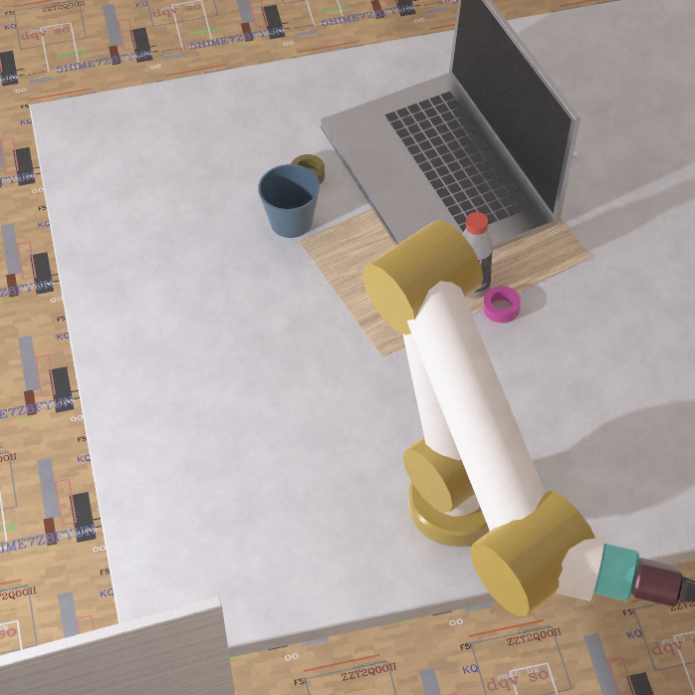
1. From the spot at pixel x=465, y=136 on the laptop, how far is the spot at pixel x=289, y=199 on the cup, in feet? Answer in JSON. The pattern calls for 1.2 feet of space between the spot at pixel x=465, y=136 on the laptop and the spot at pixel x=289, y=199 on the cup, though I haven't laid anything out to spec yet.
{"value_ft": 0.9}
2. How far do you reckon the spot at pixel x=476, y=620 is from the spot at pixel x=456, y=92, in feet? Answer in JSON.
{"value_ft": 2.8}
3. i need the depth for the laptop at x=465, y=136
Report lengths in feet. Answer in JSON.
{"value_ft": 10.1}
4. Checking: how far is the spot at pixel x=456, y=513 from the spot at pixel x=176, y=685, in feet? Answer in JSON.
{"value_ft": 1.4}
